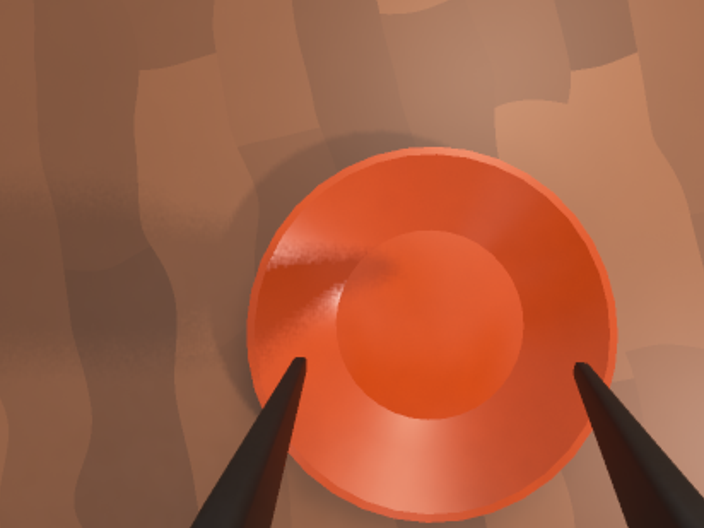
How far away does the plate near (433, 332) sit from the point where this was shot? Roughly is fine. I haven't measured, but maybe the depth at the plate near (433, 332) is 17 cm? 20 cm
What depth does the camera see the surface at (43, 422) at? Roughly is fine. 22 cm
